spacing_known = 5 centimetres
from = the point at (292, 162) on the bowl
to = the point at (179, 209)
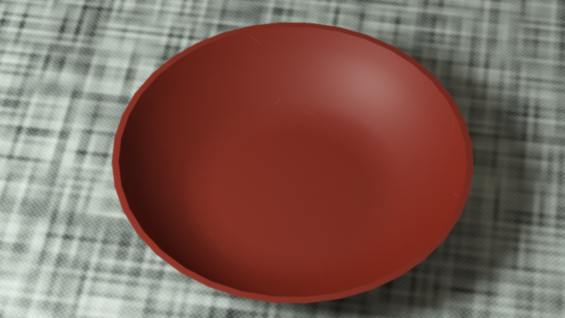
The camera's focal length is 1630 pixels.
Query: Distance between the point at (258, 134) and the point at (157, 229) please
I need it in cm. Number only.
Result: 6.8
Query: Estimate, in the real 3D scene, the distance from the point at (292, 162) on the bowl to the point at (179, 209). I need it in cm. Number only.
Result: 5
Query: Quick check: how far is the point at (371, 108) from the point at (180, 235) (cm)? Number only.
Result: 9.6
